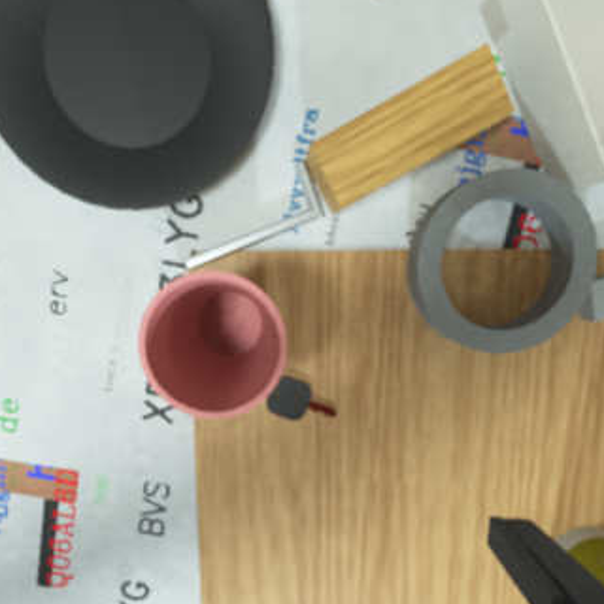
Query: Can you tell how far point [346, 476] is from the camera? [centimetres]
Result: 33.3cm
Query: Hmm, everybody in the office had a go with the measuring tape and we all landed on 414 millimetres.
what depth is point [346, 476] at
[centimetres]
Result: 41.4cm
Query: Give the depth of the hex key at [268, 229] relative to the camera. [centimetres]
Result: 39.3cm
